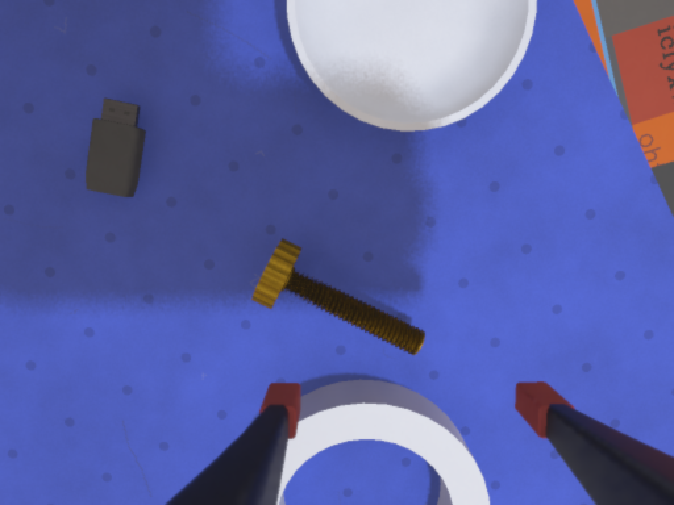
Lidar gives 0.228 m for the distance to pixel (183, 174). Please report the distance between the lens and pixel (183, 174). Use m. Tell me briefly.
Pixel (183, 174) sits 0.228 meters from the camera.
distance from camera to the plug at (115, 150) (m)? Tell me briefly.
The scene depth at the plug at (115, 150) is 0.214 meters.
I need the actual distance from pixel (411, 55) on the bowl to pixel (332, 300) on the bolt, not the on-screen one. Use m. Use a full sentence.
The distance from pixel (411, 55) on the bowl to pixel (332, 300) on the bolt is 0.125 meters.
